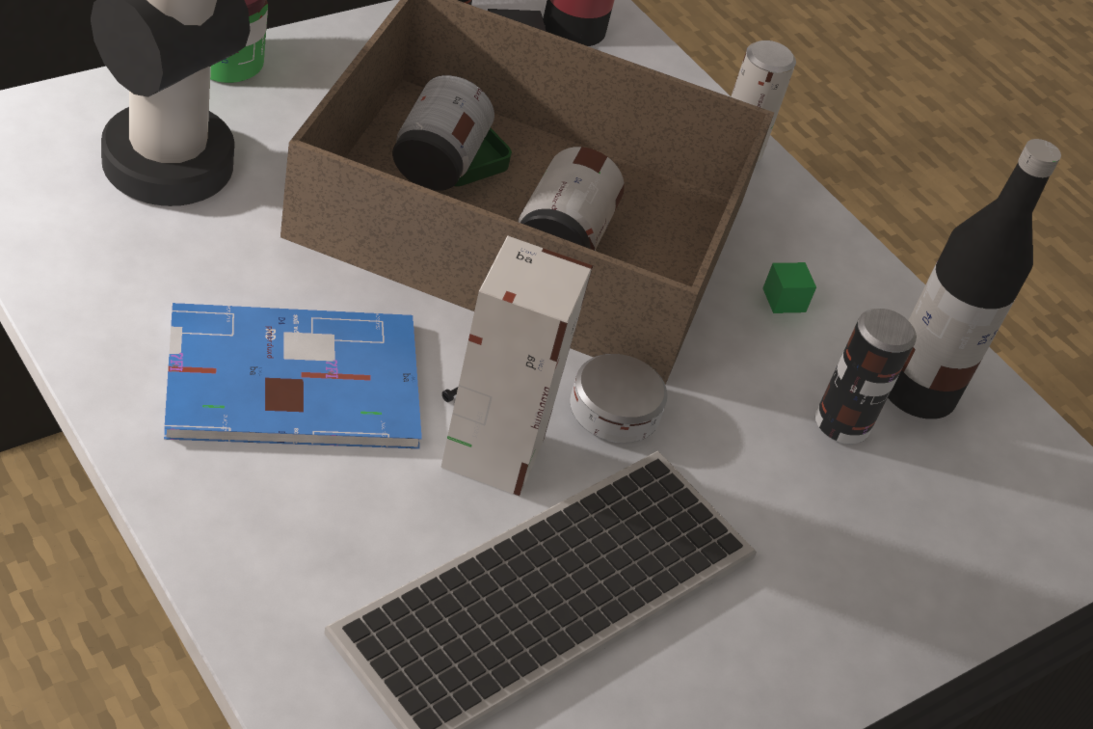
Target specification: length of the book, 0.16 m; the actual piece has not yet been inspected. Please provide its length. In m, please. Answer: 0.22
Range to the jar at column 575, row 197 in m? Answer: 1.58
